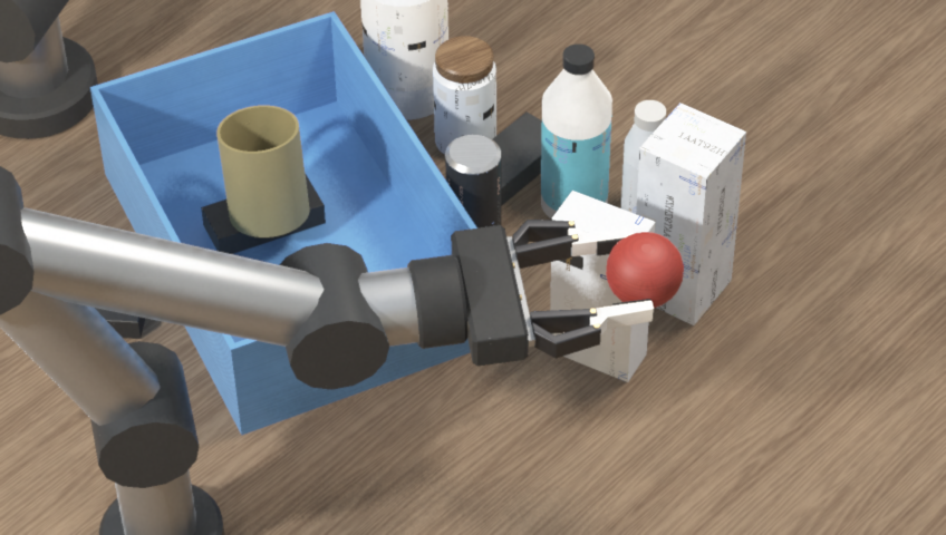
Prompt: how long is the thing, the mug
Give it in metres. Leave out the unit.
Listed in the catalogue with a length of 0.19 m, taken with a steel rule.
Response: 0.19

